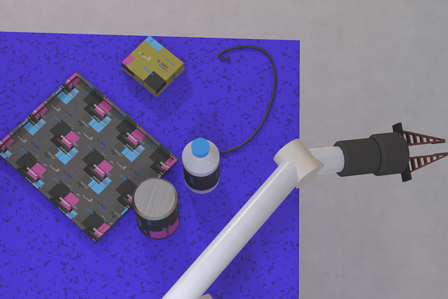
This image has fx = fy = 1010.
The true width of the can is 0.07 m.
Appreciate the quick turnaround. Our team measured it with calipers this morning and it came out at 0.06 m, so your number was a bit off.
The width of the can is 0.06 m.
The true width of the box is 0.08 m.
